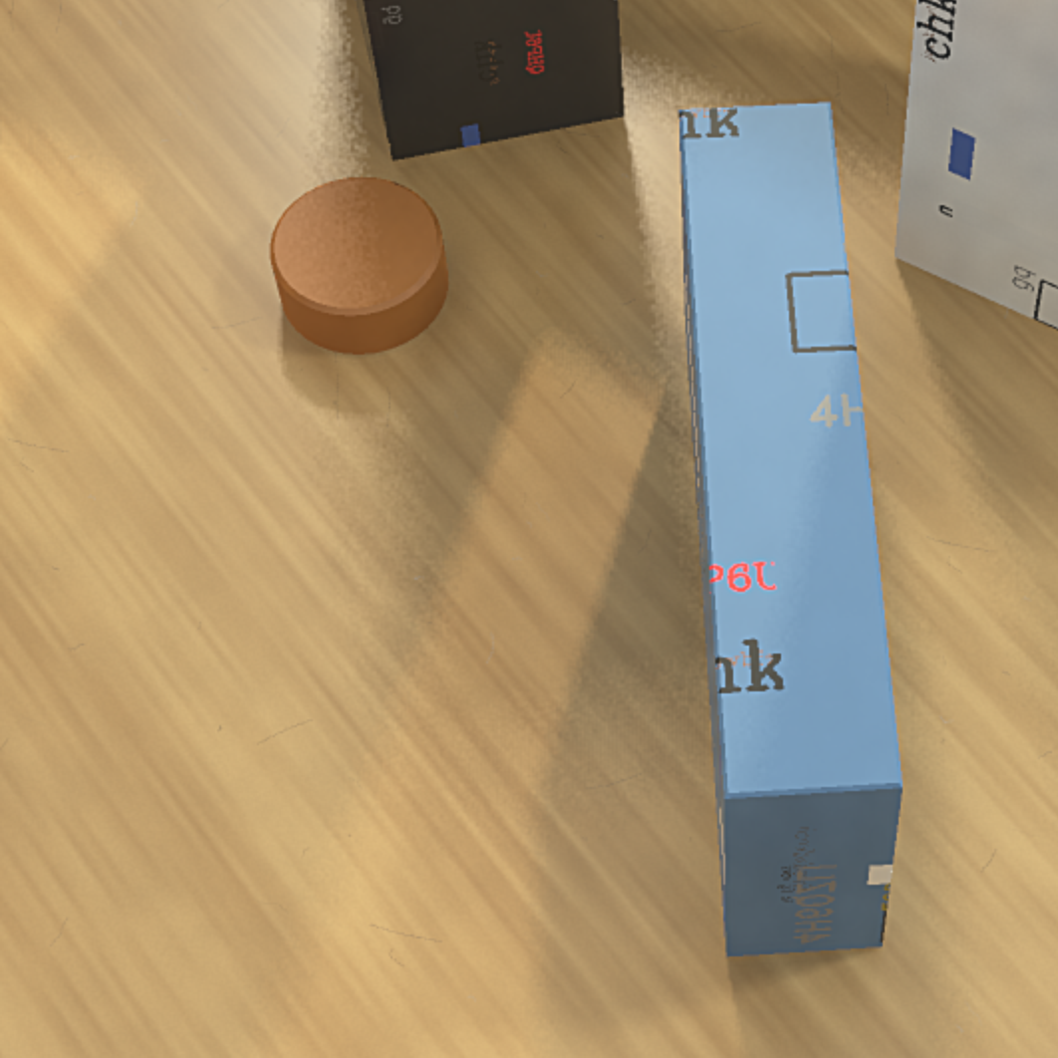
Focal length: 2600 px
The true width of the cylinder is 1.7 inches.
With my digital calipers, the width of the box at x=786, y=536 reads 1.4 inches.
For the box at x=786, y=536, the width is 1.4 inches.
